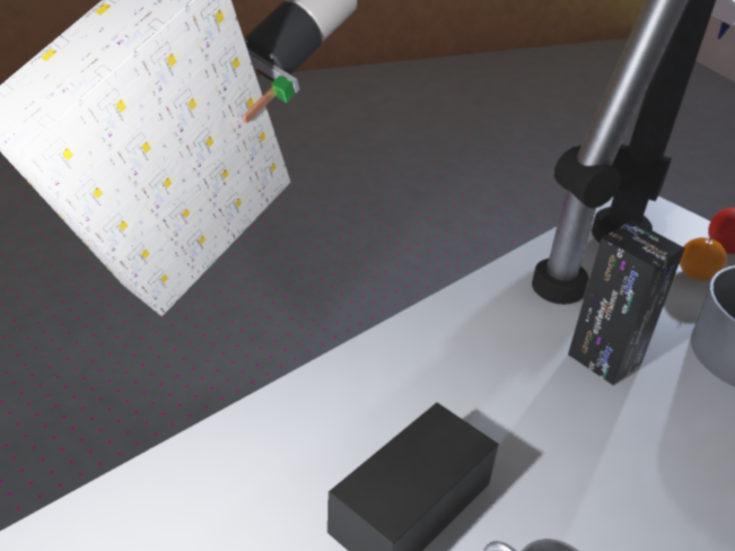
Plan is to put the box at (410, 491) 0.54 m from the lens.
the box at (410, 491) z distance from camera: 0.75 m.
